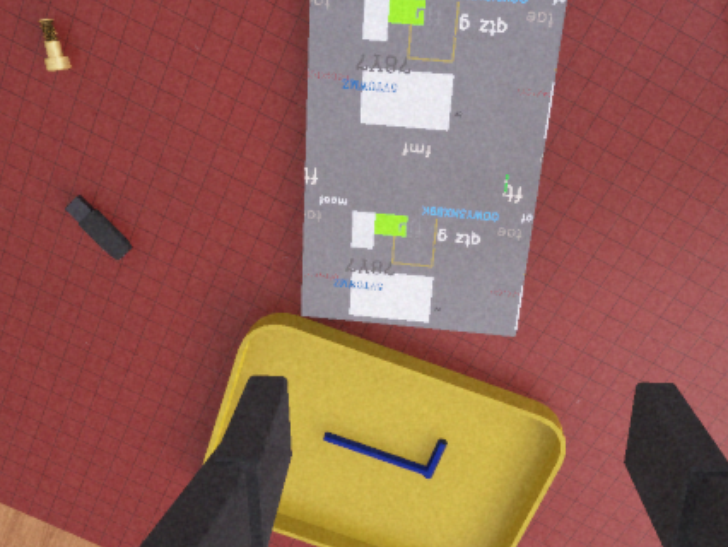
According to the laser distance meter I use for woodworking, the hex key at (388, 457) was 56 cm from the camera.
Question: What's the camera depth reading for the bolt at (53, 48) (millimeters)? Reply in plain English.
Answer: The range from the camera to the bolt at (53, 48) is 471 mm.

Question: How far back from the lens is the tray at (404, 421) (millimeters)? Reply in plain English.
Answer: The tray at (404, 421) has a depth from the camera of 554 mm.

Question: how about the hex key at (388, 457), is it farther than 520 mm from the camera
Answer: yes

